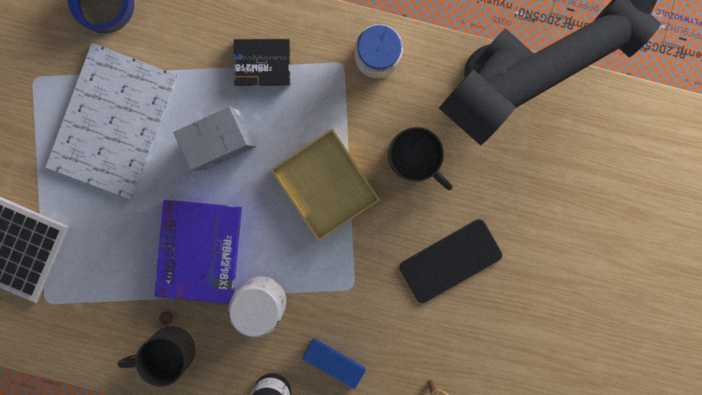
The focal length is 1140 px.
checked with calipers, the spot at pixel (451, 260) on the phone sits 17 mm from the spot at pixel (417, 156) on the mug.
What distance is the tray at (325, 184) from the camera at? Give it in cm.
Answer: 179 cm
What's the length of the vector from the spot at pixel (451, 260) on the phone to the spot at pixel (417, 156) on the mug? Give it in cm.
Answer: Roughly 17 cm. The 17 mm figure must have the wrong number or unit.
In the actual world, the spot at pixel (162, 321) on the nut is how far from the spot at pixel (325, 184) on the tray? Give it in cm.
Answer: 33 cm
